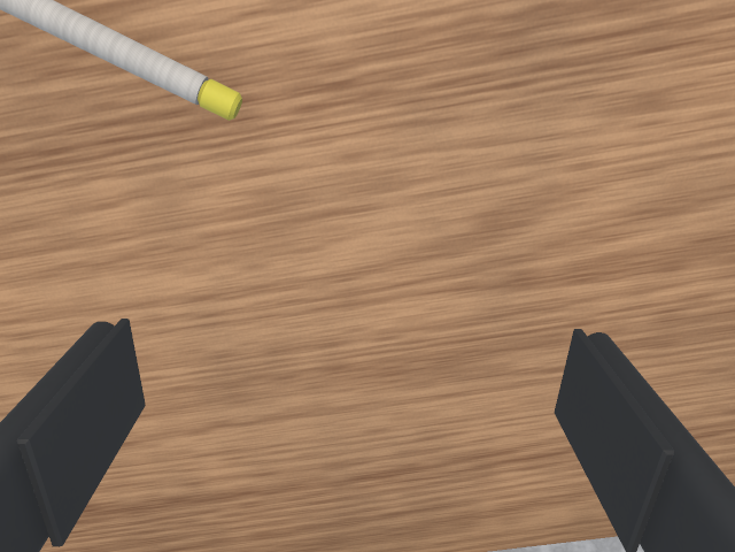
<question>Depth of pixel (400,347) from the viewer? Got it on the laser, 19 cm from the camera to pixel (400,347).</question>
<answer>19 cm.</answer>
